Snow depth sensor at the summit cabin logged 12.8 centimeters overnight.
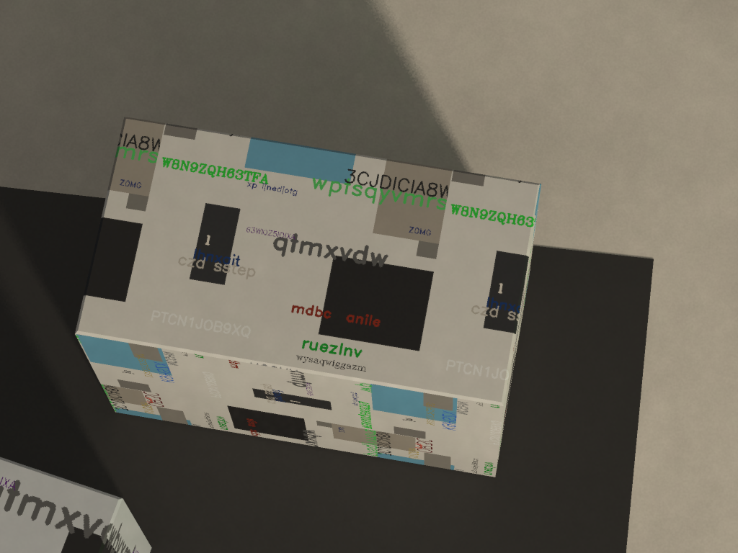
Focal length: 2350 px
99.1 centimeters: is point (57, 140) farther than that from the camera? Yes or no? No
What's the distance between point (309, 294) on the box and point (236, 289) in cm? 2.1
